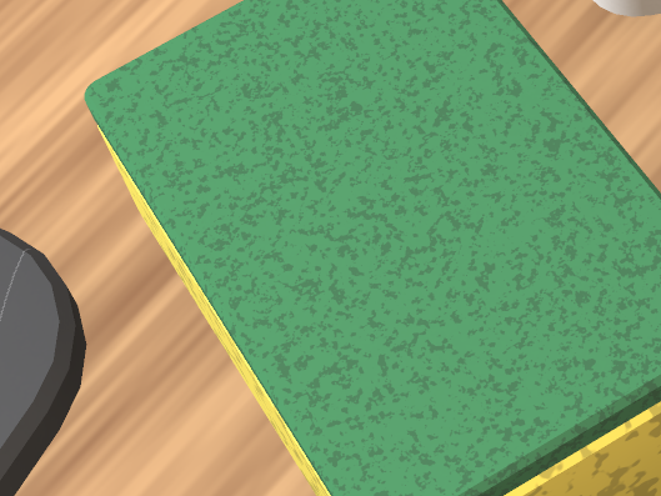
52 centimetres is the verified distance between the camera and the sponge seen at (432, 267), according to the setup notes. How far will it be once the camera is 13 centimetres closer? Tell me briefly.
That comes to 39 centimetres.
